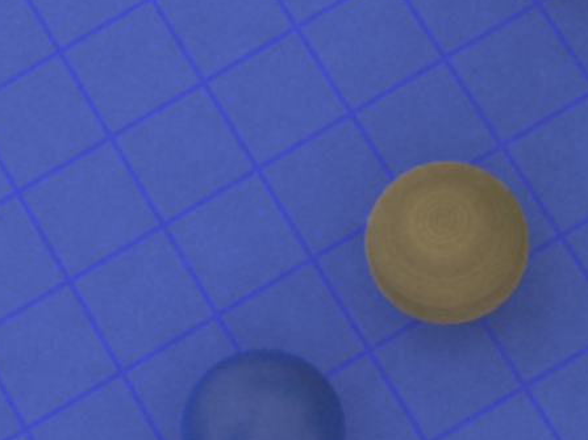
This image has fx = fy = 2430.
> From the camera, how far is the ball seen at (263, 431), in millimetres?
roughly 806 millimeters
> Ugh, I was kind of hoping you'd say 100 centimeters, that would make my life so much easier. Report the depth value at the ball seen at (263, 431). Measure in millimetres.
roughly 806 millimeters
